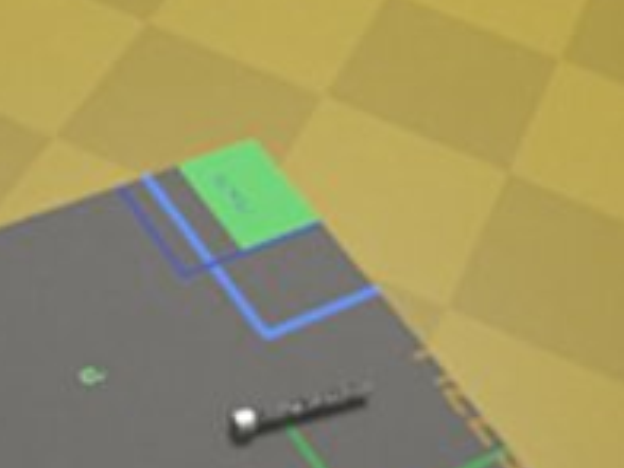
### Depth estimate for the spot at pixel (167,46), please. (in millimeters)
Around 415mm

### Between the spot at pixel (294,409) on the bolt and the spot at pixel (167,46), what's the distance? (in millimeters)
Around 177mm

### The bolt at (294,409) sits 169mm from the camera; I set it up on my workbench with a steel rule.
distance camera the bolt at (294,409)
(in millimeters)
169mm

